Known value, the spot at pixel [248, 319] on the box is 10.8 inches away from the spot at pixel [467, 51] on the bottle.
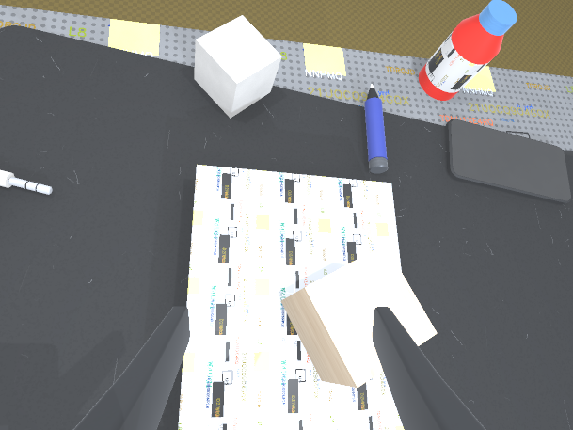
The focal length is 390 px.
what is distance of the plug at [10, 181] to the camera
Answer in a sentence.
It's 9.7 inches away.
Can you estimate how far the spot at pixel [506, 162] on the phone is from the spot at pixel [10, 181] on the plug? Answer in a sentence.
I get 15.4 inches.
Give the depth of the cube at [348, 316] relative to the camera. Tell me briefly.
7.6 inches from the camera.
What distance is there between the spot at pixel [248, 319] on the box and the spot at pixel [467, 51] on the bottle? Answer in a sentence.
The answer is 10.8 inches.
